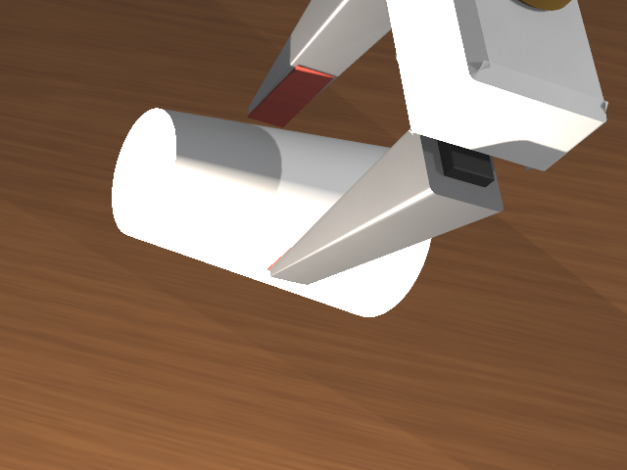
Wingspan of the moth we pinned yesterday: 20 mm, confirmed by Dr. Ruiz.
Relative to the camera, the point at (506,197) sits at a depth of 1271 mm.
